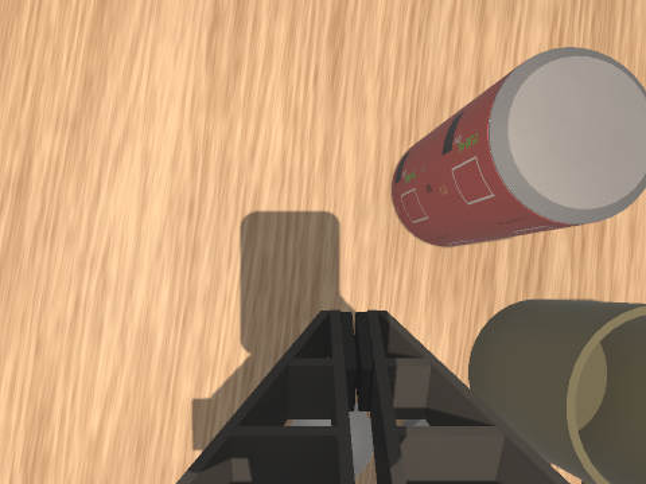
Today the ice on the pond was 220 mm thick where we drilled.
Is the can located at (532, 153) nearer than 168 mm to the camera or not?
Nope
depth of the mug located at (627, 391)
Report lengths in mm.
324
